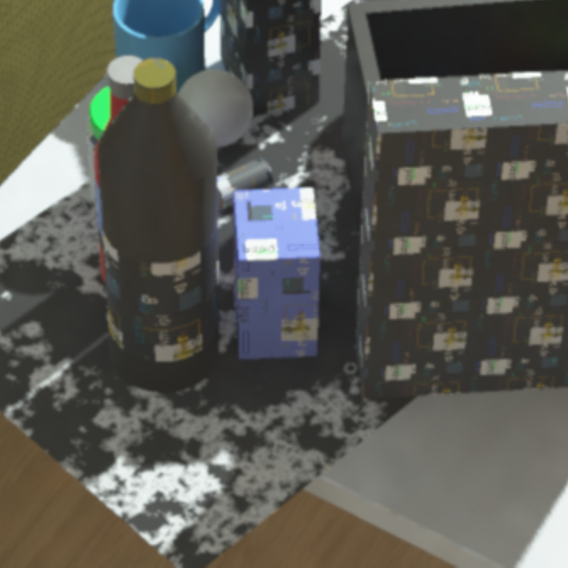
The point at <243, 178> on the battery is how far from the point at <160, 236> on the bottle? about 27 cm
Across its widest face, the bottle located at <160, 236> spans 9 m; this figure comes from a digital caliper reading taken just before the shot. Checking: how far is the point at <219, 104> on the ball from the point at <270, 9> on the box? about 9 cm
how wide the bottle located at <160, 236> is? 9 m can't be right. It looks like about 9 cm.
